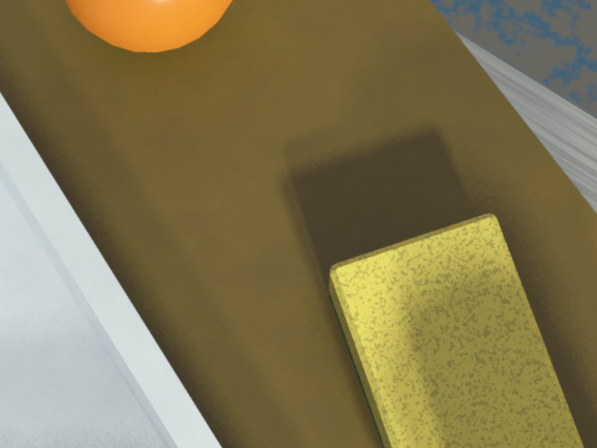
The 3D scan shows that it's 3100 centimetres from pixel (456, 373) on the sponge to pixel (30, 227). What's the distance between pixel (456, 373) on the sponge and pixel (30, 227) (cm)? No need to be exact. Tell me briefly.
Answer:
Roughly 15 centimetres. The 3100 centimetres figure must have the wrong number or unit.
